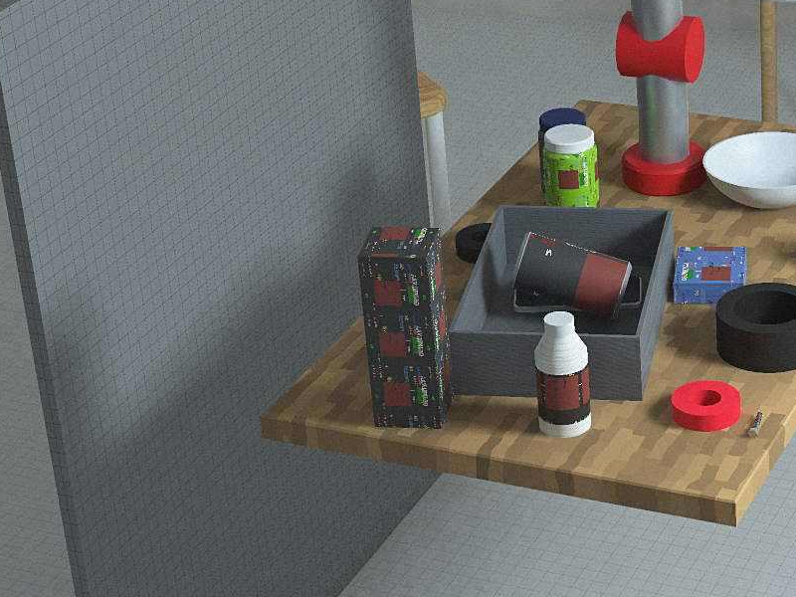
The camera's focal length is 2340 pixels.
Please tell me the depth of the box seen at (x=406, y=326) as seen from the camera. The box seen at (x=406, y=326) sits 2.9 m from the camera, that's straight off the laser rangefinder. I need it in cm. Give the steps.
Depth ≈ 290.0 cm, as given
So the depth is 290.0 cm.
